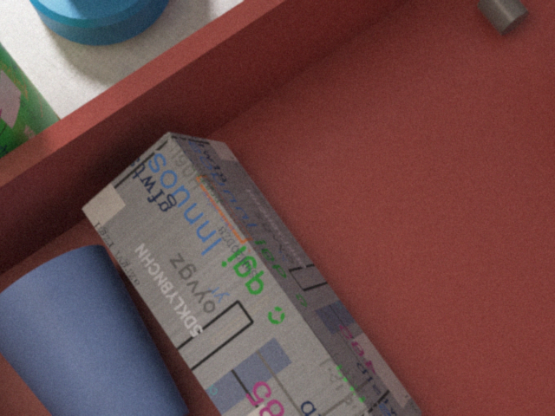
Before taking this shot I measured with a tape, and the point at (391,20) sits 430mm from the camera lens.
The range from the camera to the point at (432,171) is 411mm.
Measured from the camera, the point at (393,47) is 427mm away.
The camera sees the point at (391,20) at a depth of 430mm.
